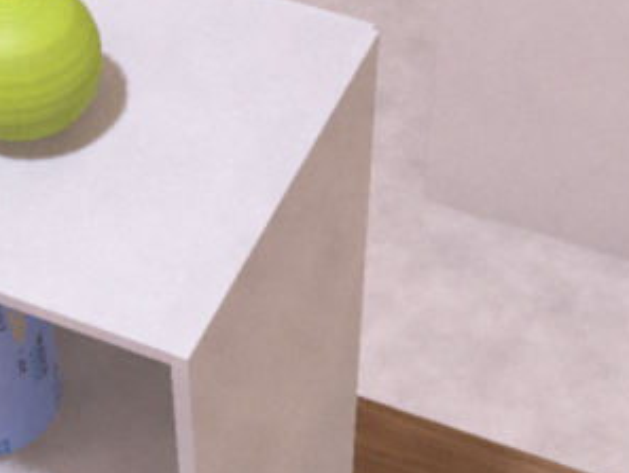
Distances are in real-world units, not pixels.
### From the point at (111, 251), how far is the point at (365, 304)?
about 67.7 inches

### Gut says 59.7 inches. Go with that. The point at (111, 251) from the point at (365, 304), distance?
about 67.7 inches

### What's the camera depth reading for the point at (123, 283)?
about 20.9 inches

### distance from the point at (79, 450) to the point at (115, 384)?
about 1.6 inches

